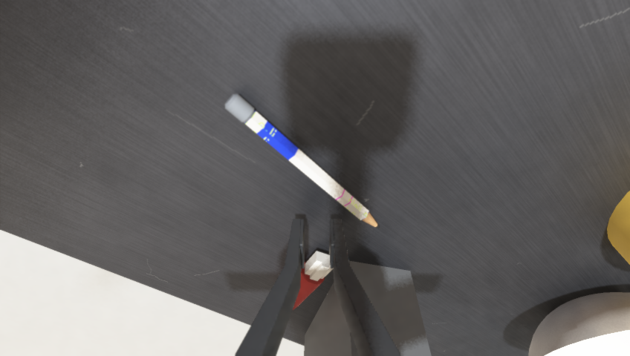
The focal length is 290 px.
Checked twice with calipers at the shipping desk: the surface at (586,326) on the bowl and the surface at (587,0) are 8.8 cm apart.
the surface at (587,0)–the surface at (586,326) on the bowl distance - 8.8 cm.
